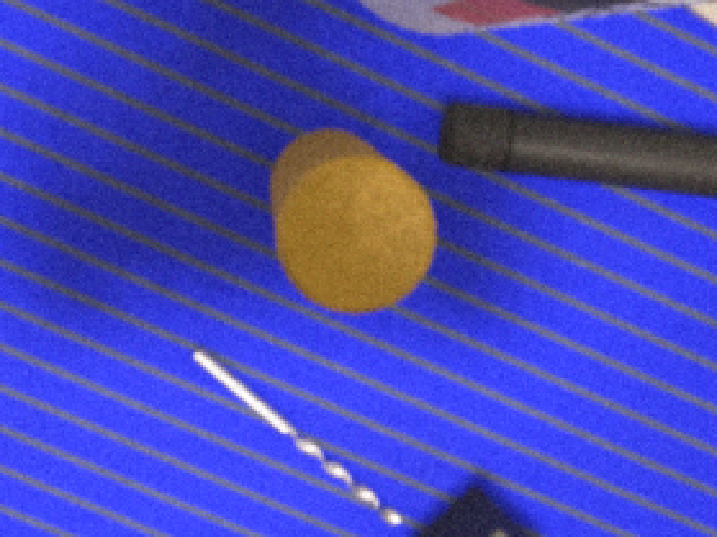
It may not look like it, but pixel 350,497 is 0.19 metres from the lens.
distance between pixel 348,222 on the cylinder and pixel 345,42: 0.057 metres.
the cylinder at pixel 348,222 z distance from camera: 0.126 metres.
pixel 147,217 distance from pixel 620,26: 0.09 metres.
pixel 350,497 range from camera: 0.19 metres.
